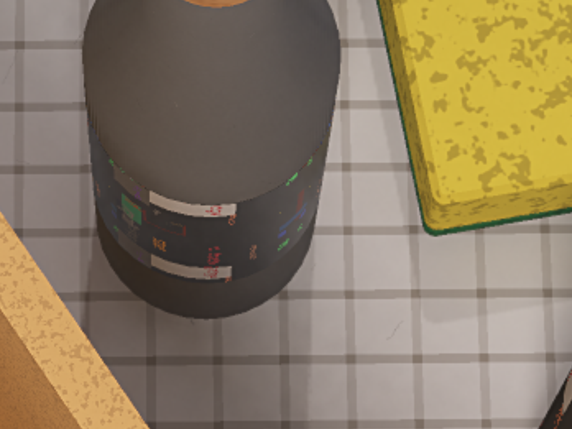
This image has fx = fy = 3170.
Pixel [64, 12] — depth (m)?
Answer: 0.879 meters
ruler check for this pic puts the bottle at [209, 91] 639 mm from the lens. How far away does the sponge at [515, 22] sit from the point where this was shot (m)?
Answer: 0.774 meters
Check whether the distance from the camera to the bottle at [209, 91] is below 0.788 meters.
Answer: yes
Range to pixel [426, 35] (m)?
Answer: 0.772 meters
